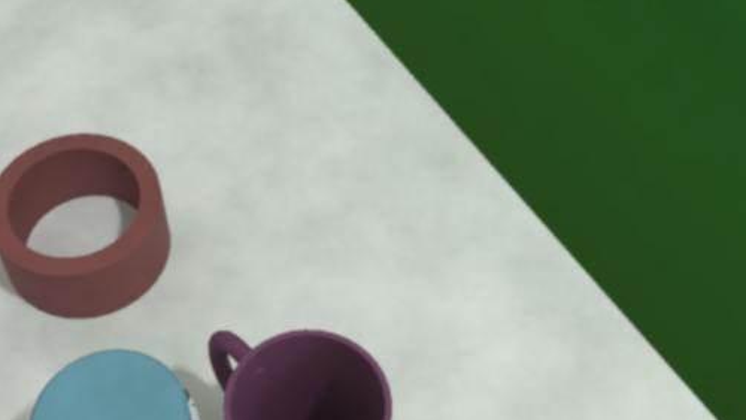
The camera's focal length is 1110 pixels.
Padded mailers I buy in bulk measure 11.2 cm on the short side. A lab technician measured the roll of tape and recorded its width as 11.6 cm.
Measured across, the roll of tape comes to 11.6 cm.
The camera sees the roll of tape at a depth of 82.4 cm.
